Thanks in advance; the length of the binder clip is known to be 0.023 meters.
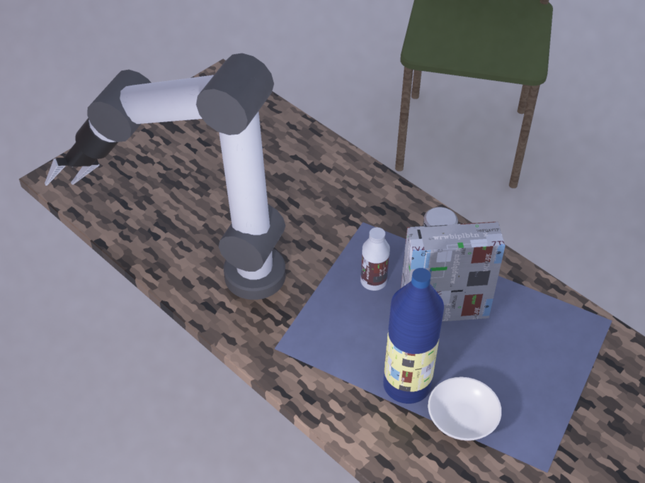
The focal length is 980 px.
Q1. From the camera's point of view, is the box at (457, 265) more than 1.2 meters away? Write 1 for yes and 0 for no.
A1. 1

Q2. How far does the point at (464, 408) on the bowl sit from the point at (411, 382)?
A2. 0.12 meters.

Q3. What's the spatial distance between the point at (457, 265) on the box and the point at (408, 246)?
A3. 0.09 meters.

